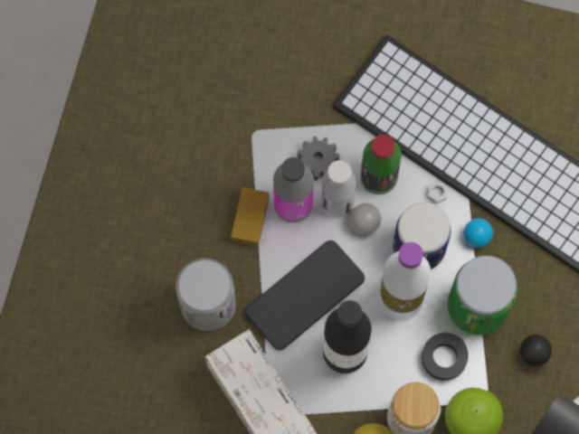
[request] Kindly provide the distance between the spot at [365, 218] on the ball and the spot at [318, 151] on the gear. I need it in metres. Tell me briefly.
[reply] Looks like 0.12m.
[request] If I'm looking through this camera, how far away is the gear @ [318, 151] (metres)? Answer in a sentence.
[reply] Its depth is about 2.5m.
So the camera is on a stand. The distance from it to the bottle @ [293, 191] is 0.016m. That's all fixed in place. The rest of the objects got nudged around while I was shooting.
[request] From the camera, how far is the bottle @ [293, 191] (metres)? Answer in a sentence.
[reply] I think there's been a mix-up: it looks like 2.37m, not 0.016m.
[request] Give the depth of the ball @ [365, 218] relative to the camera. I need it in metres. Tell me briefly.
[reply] Roughly 2.45m.
